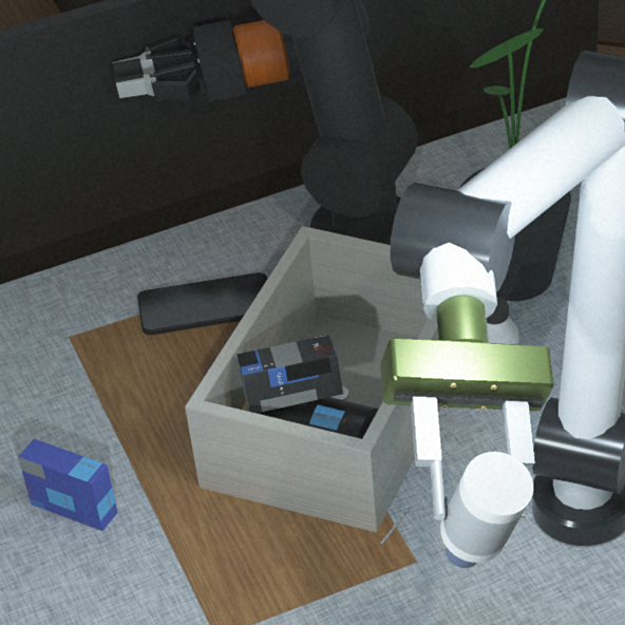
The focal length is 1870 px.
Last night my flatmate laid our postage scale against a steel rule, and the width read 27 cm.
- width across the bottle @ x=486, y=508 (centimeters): 5
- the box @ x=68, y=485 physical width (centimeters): 10
